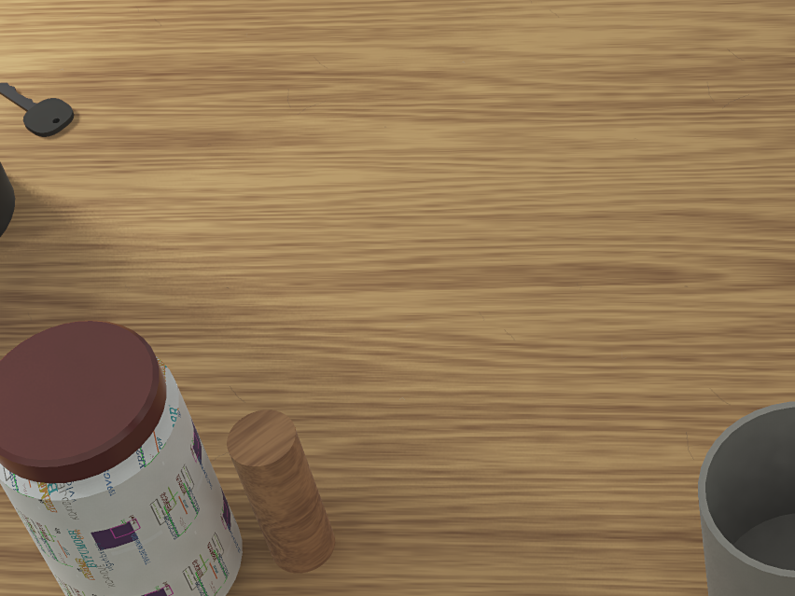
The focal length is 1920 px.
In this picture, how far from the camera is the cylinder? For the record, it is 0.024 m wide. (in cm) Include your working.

Actual size: about 2.4 cm (as stated)
Edges: (251, 504), (313, 478)
Apparent size = sqrt((313 - 251)^2 + (504 - 478)^2) = 67 px
Depth = focal length * actual size / apparent size = 1920 * 2.4 / 67 = 68.8 cm
